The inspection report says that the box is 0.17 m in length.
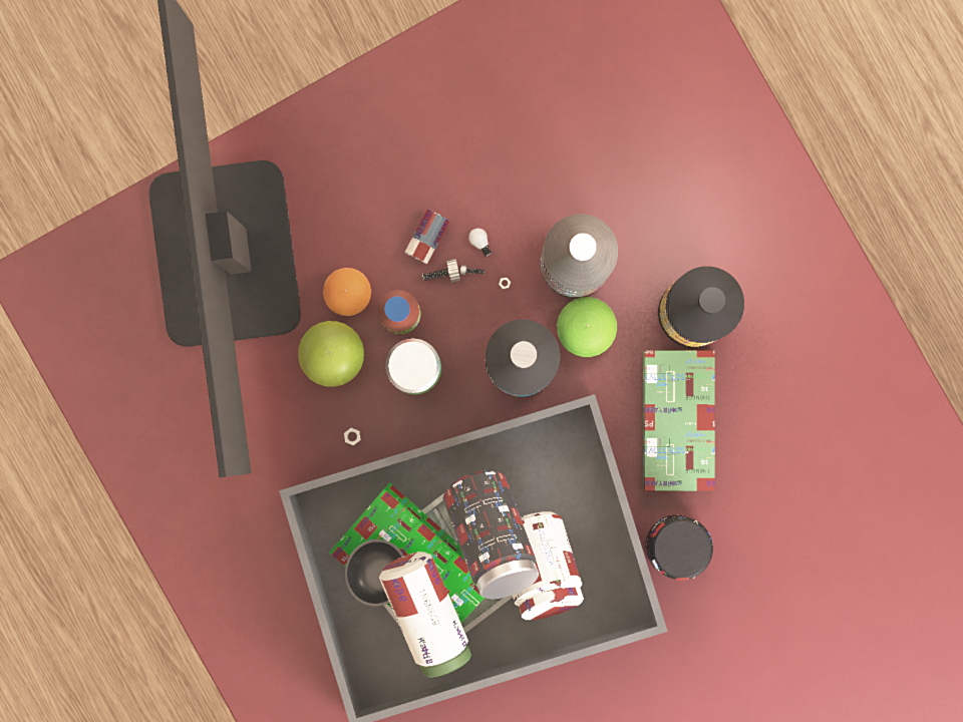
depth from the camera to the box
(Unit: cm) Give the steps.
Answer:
True size = 17.0 cm (as stated)
Opposite edges: (678, 350), (678, 490)
Size in pixels = 490 - 350 = 140 px
Focal length ≈ 2890 px
Depth = focal length · true size / size in pixels = 2890 · 17.0 / 140 = 350.9 cm
